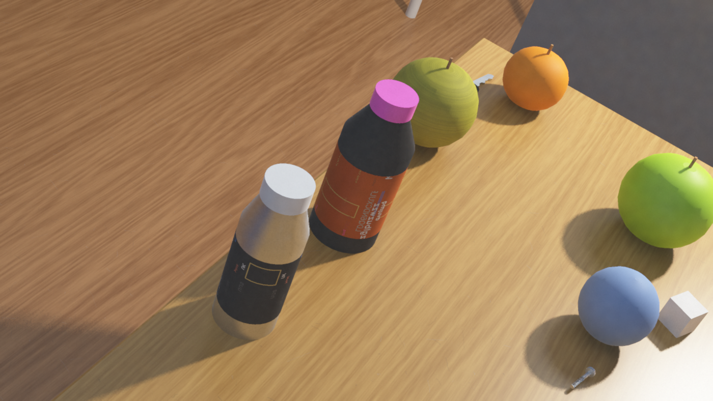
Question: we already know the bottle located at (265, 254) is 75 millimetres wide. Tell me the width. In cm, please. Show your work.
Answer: True size: about 7.5 cm (as stated)
There's nothing to calculate: the width is 7.5 cm.
